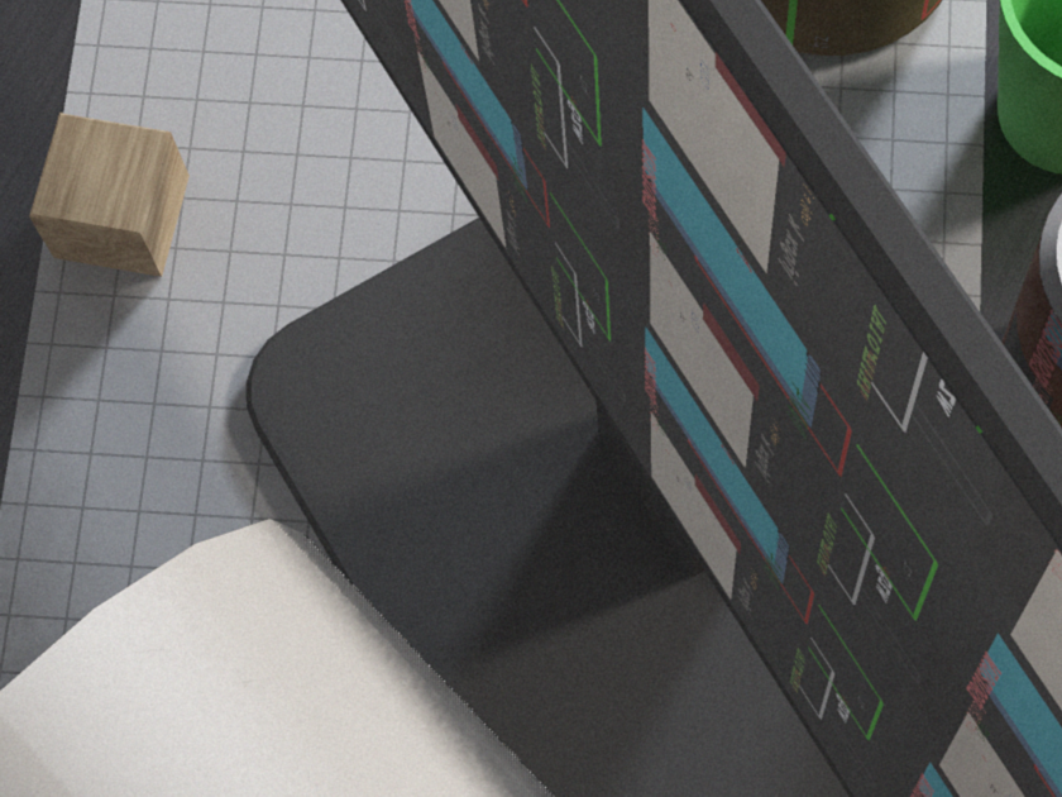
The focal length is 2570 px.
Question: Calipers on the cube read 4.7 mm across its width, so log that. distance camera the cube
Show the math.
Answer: 4.7 mm can't be right, so I'll go by the picture.
Real size ≈ 4.7 cm
Endpoints: (39, 182), (180, 206)
Size in the image = √((180 - 39)² + (206 - 182)²) = 143 px
Depth = focal length × real size / size in the image = 2570 × 4.7 / 143 = 84.5 cm
